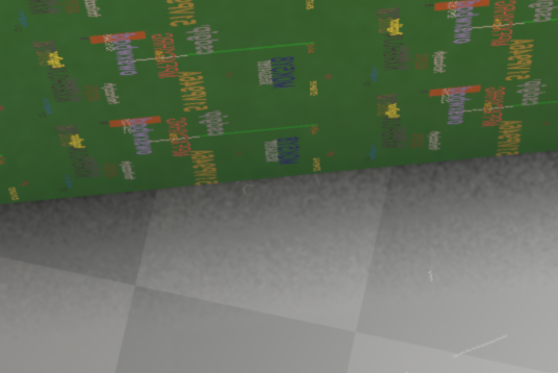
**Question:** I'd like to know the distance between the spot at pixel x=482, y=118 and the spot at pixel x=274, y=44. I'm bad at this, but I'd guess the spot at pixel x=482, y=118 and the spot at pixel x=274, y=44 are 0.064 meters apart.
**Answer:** 0.087 meters

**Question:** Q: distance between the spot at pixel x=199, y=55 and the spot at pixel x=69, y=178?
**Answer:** 0.096 meters

